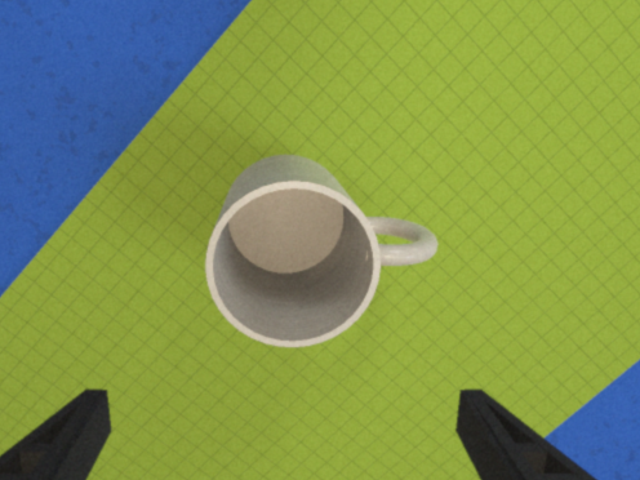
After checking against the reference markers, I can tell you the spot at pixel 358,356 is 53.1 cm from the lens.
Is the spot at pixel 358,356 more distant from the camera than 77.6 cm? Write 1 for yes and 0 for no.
0
